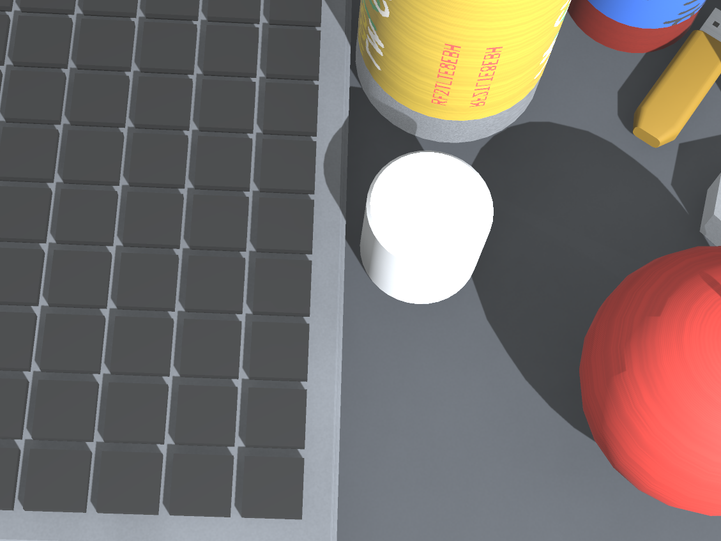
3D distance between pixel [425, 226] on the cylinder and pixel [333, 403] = 0.055 m
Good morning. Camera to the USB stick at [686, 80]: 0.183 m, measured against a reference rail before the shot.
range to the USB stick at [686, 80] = 0.183 m
